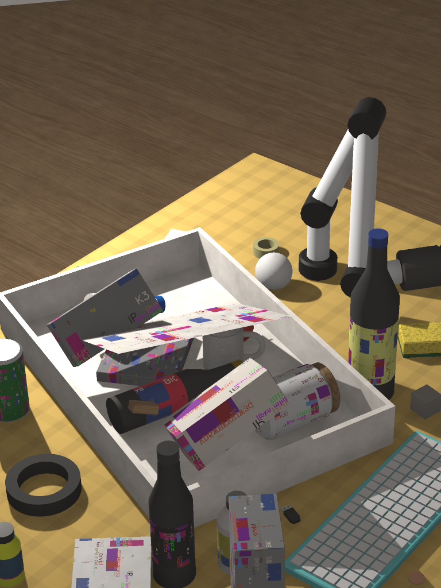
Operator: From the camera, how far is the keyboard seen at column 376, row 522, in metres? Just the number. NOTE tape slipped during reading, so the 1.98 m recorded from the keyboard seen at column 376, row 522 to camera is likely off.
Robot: 2.07
